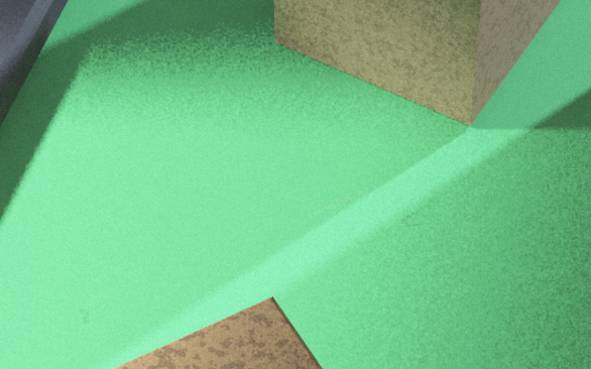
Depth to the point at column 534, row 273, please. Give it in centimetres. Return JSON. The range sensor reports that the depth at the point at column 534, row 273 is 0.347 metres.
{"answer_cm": 34.7}

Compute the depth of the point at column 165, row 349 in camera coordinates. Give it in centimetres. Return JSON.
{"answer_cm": 30.5}

